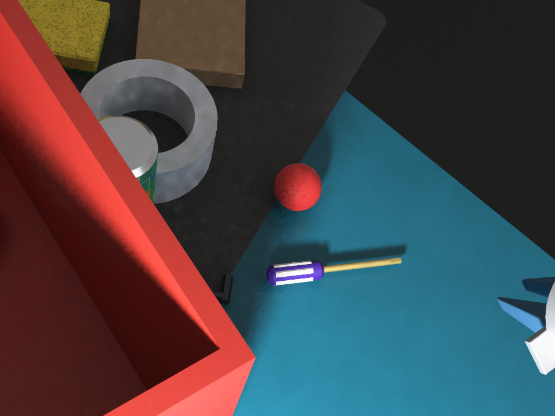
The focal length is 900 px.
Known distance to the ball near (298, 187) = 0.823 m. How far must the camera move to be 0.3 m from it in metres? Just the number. 0.523
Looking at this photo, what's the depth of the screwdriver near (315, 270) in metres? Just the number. 0.811
